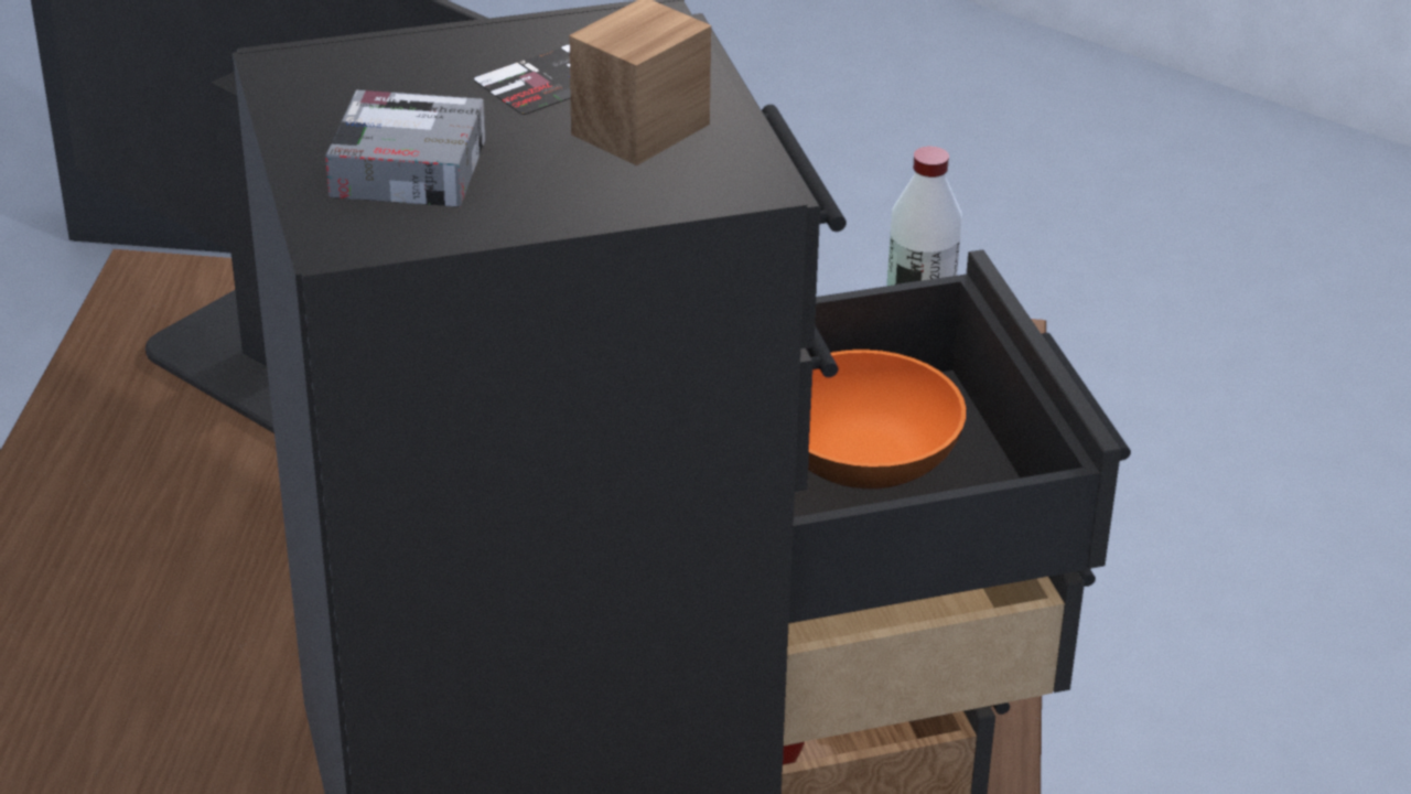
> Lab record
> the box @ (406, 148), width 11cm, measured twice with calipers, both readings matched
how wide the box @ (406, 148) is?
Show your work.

True span ≈ 11.0 cm (given)
So the width is 11.0 cm.
